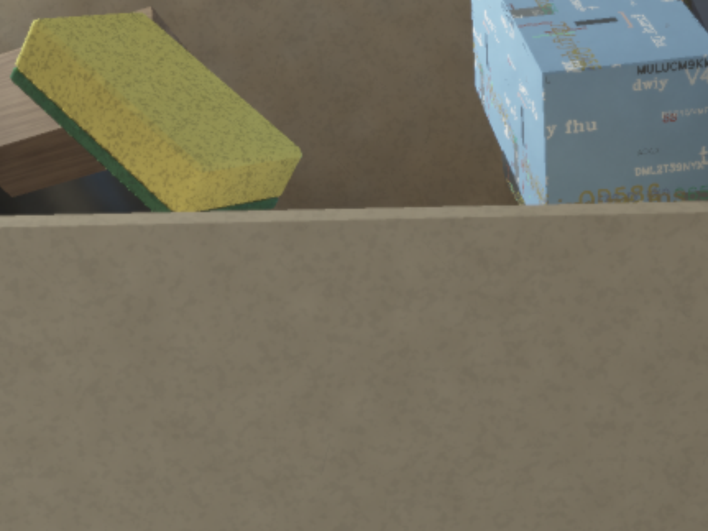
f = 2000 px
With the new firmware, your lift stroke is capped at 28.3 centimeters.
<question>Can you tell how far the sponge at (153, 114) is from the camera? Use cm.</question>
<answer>82.2 centimeters from the camera.</answer>
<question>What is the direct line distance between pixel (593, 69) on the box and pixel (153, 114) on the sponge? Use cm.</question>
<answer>Roughly 18.1 centimeters.</answer>
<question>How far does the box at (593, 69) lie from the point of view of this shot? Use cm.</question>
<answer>That's 77.5 centimeters.</answer>
